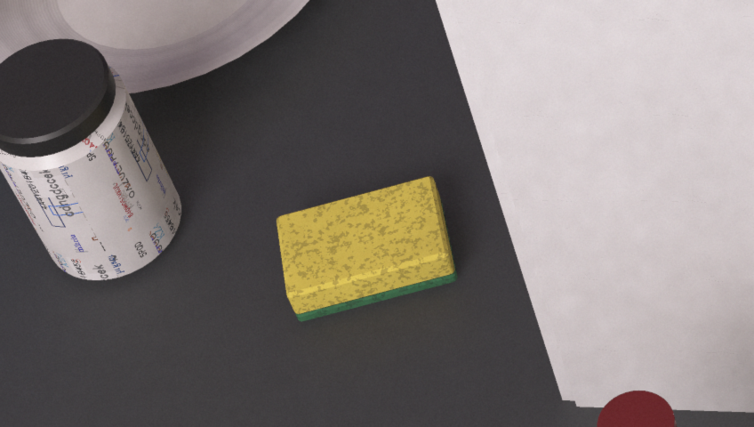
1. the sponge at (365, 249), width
2.4 inches.
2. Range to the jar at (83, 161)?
45.6 inches.
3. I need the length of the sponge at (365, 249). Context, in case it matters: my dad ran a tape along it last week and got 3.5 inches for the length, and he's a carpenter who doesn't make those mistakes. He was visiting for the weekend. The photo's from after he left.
3.5 inches.
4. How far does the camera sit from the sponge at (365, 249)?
46.2 inches.
